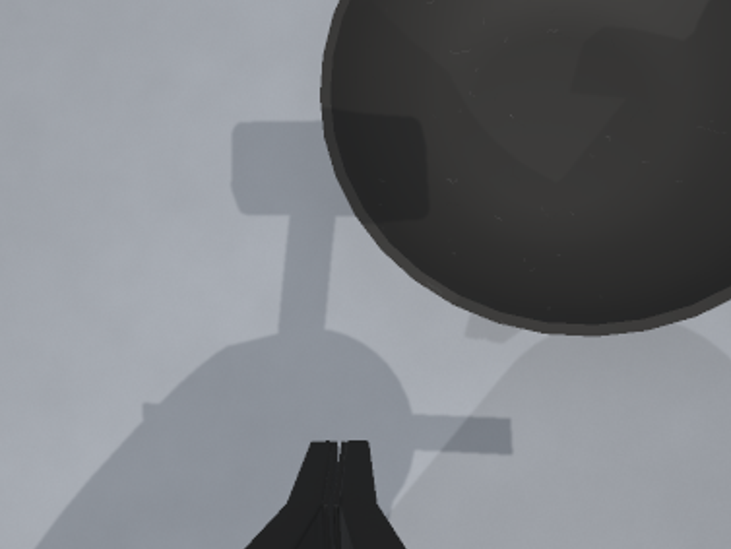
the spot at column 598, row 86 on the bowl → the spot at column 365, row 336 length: 11 centimeters.
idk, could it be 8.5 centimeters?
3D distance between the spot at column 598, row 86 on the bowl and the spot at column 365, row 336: 11 centimeters.
